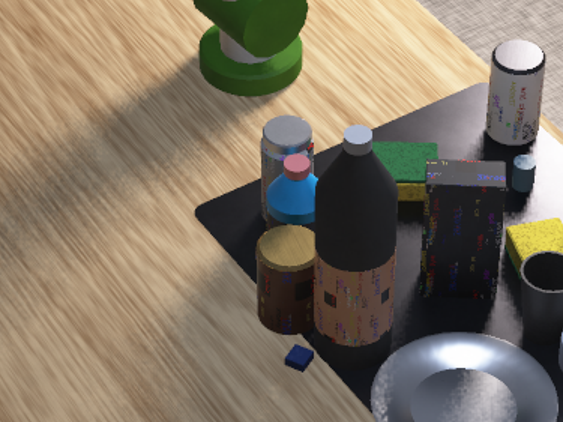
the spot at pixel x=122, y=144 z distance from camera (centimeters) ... 261
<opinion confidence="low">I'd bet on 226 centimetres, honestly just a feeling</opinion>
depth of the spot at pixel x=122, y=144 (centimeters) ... 261
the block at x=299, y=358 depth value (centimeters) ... 233
